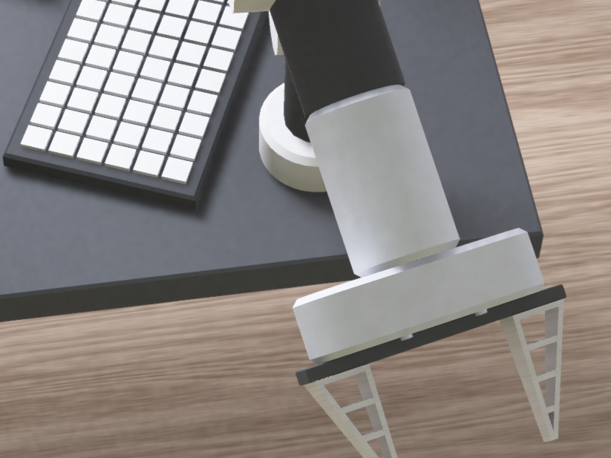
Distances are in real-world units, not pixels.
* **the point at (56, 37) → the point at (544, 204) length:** 37.3 inches.
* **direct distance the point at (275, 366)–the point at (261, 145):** 31.3 inches.
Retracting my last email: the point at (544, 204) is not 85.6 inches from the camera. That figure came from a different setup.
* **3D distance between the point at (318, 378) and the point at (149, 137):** 22.2 inches.
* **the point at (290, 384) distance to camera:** 84.9 inches.
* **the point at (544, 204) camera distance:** 90.3 inches.
